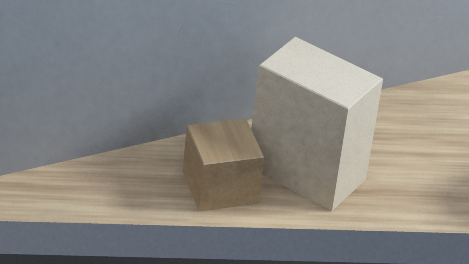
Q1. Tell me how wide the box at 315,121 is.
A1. The box at 315,121: about 87 millimeters.

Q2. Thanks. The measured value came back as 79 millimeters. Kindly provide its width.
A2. 79 millimeters

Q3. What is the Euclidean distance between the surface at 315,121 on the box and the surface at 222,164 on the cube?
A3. I get 59 millimeters.

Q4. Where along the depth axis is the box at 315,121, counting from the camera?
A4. The camera is 1080 millimeters from the box at 315,121.

